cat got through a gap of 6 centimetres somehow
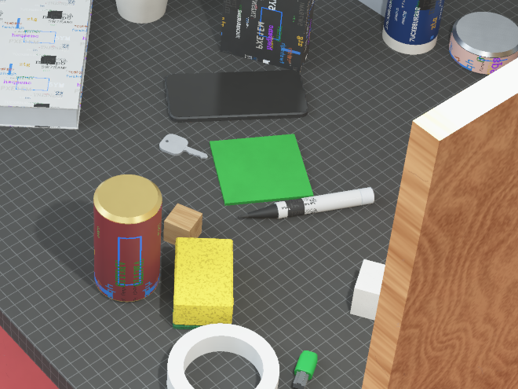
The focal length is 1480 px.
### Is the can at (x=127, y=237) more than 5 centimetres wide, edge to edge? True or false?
true

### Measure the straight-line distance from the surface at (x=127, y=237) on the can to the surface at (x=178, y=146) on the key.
25 centimetres

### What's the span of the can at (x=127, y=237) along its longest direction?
13 centimetres

